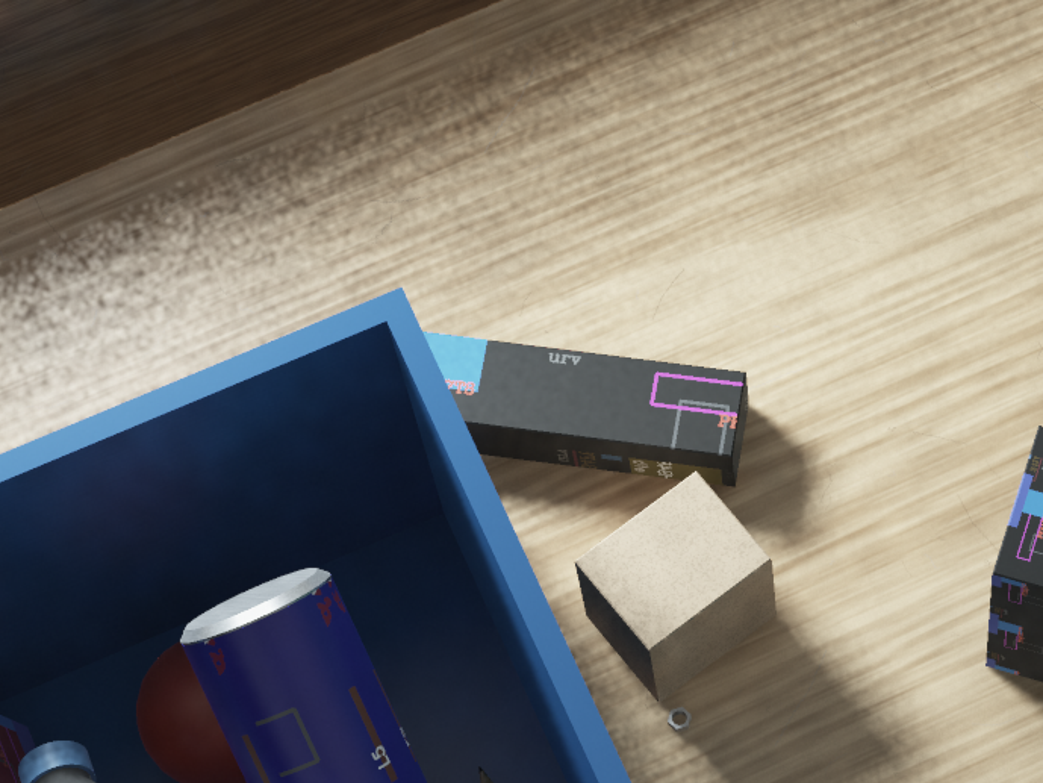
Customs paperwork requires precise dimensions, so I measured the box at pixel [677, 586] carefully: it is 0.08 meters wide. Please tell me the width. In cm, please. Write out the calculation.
True size: about 8.0 cm (from the question)
There's nothing to calculate: the width is 8.0 cm.
